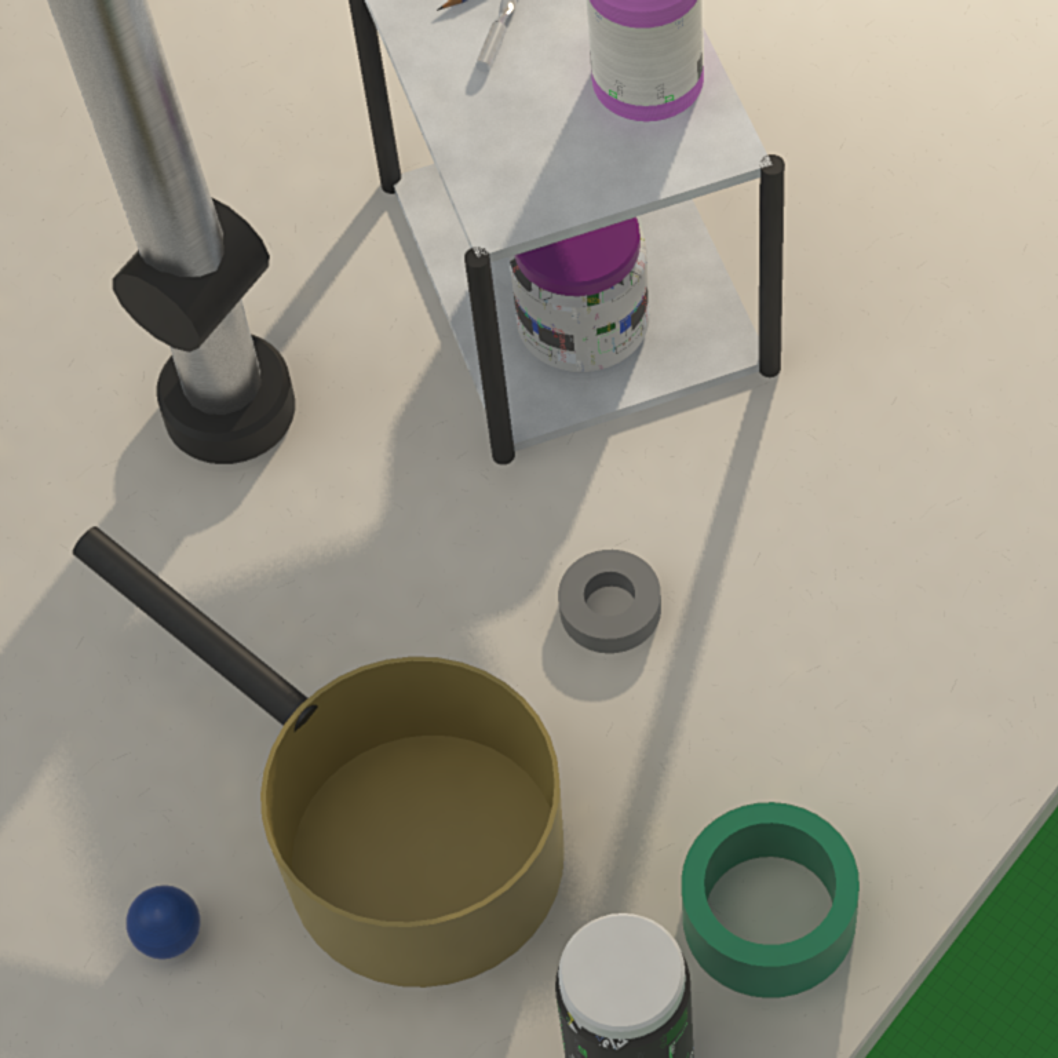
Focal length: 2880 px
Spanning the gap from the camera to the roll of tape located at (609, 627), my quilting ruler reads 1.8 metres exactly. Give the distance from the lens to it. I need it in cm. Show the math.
Distance from the camera = 180.0 cm (from the question)
So the depth is 180.0 cm.
